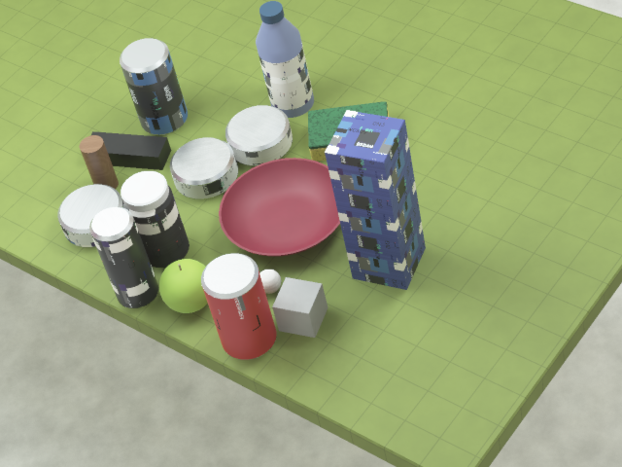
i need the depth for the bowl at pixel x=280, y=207 ~1.92 meters
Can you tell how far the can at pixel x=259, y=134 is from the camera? ~1.97 meters
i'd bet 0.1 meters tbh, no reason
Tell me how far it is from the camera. ~1.97 meters
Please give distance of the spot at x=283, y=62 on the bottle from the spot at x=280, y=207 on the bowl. ~0.19 meters
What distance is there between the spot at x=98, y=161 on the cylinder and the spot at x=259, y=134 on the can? ~0.21 meters
